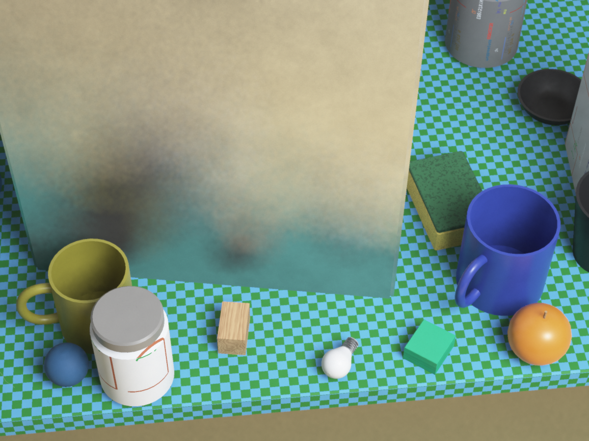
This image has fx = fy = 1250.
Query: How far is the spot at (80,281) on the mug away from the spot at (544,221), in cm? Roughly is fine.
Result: Around 47 centimetres
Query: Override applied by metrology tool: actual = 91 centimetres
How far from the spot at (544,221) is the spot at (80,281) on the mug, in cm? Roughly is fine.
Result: 91 centimetres
